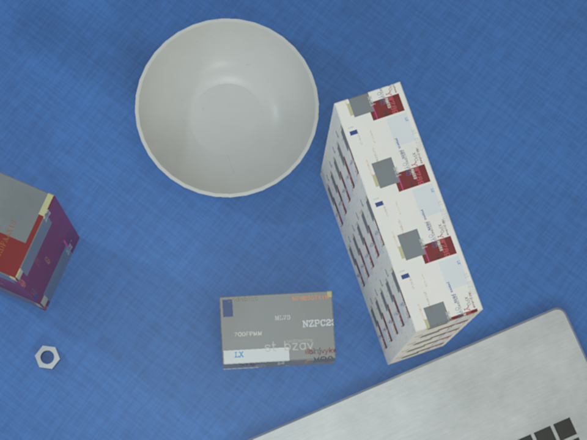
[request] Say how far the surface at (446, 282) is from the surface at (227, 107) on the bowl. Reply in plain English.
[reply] Straight line: 37 cm.
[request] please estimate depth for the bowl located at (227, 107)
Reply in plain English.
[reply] About 159 cm from the camera.
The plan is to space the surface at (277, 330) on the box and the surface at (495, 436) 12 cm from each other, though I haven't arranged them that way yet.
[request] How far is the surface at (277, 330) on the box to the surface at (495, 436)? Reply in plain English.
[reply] Just about 22 cm.
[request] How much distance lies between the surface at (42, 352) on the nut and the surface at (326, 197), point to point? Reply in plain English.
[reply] Just about 29 cm.
